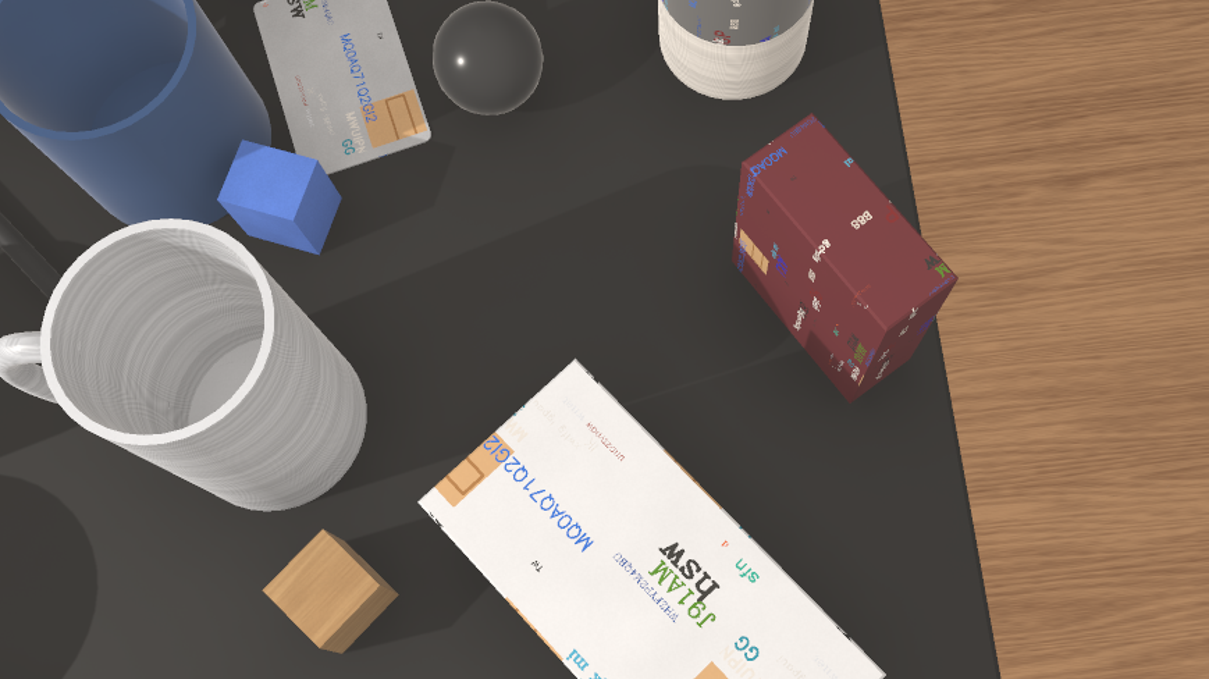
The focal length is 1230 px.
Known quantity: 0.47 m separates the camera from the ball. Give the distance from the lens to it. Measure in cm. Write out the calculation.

Distance ≈ 47.0 cm (given)
Answer: 47.0 cm
